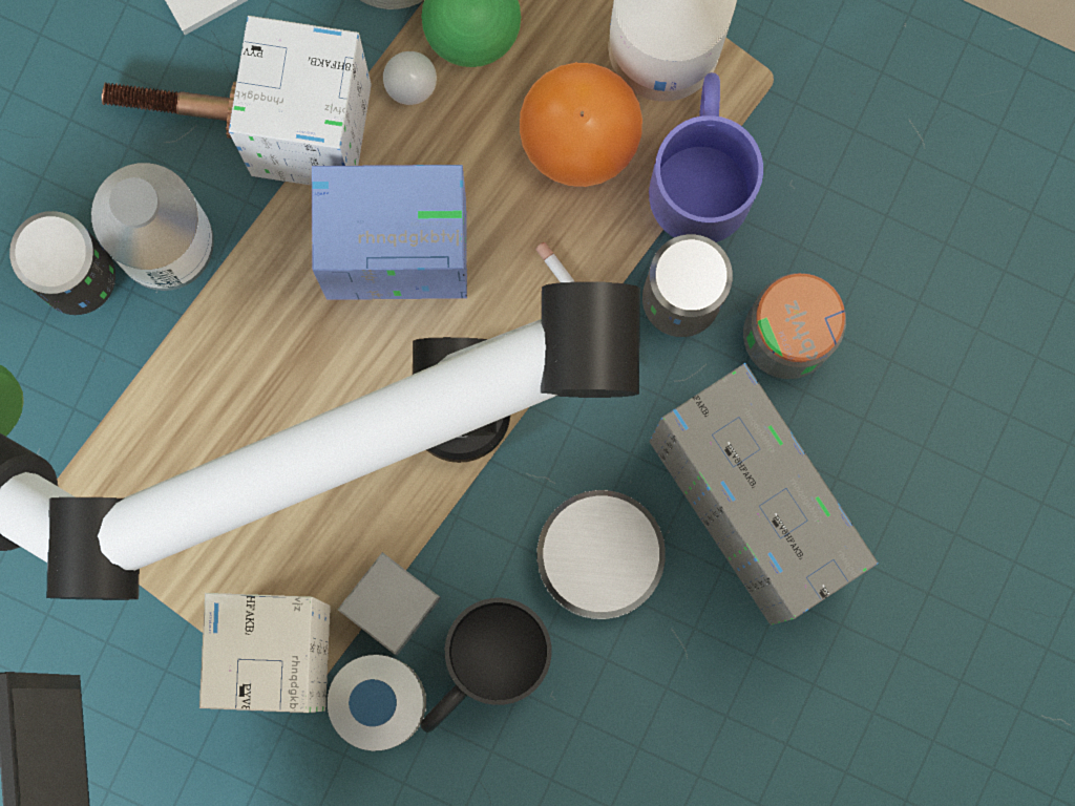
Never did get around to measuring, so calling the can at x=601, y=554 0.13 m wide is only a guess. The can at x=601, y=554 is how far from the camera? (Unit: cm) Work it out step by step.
True size ≈ 8.4 cm
Opposite edges: (538, 554), (665, 554)
Size in the image = 665 - 538 = 127 px
Focal length ≈ 3460 px
Depth = focal length * true size / size in the image = 3460 * 8.4 / 127 = 228.9 cm
